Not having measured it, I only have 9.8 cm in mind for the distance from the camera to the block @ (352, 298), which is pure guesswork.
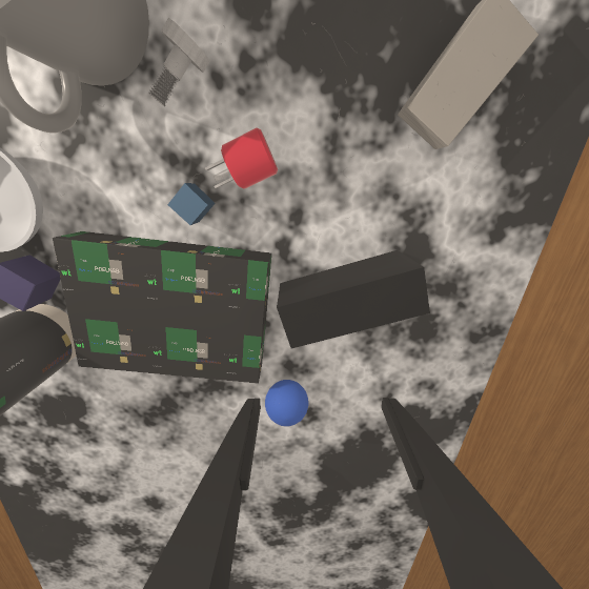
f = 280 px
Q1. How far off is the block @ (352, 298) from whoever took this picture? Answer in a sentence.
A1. It's 19.7 cm away.

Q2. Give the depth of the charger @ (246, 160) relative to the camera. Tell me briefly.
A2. Depth: 18.1 cm.

